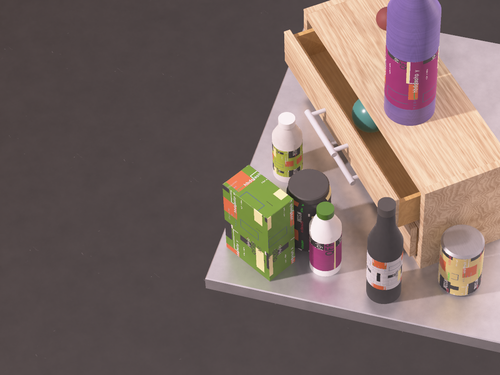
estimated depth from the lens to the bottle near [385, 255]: 10 ft
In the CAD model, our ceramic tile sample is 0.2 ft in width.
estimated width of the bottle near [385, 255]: 0.2 ft
